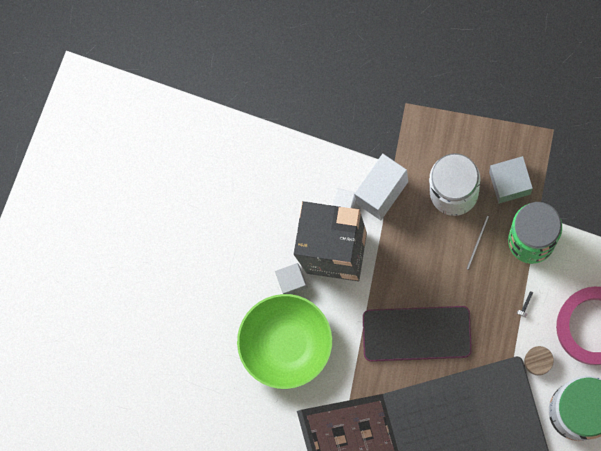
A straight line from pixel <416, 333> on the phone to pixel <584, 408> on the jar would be 0.3 m long.
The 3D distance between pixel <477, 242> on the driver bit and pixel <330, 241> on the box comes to 0.3 m.
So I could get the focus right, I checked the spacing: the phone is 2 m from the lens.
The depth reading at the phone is 2 m.
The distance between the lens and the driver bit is 2 m.
